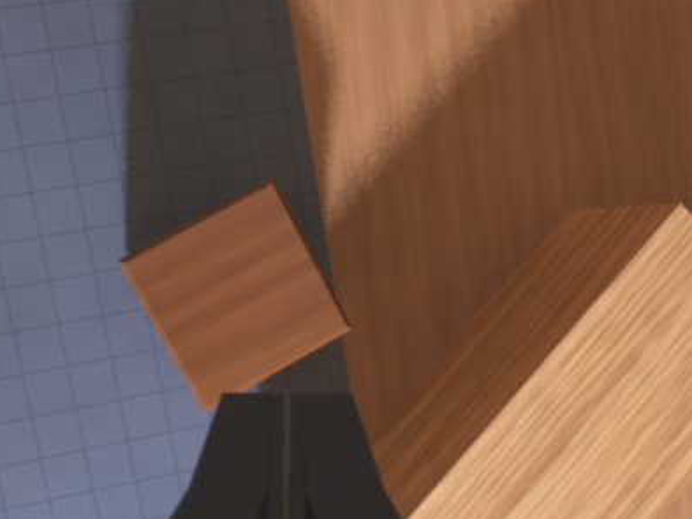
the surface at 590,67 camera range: 0.25 metres
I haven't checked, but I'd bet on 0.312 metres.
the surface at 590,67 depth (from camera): 0.25 metres
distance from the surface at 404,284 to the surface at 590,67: 0.09 metres
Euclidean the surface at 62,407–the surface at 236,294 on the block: 0.072 metres
